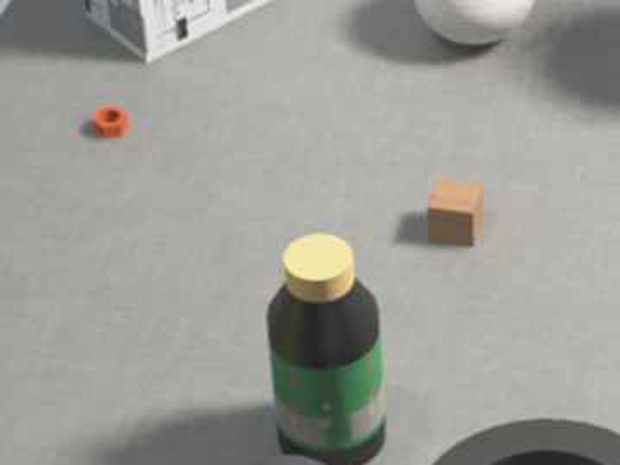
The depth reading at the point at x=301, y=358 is 4.4 feet.
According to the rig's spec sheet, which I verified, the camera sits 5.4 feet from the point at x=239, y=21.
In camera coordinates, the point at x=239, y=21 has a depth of 5.4 feet.
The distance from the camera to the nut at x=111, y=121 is 5.2 feet.
